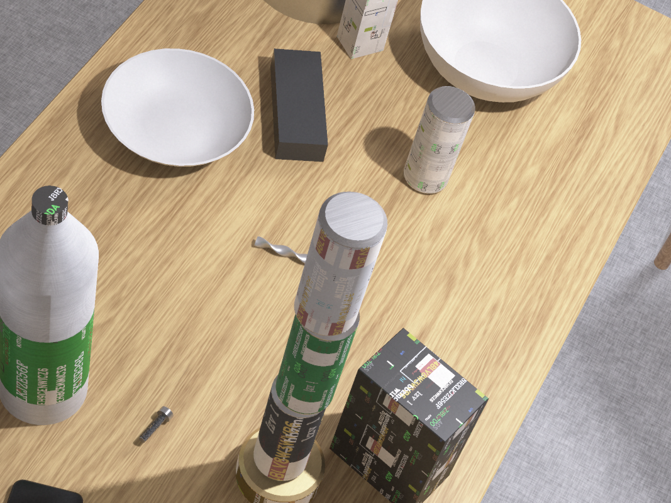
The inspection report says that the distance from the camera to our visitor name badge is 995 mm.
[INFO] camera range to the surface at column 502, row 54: 1890 mm
